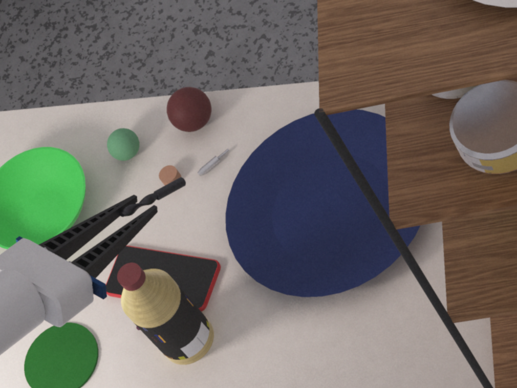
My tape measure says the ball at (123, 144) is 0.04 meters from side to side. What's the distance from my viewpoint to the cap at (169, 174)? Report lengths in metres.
2.21 meters.
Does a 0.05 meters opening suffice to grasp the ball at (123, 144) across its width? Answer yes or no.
Yes.
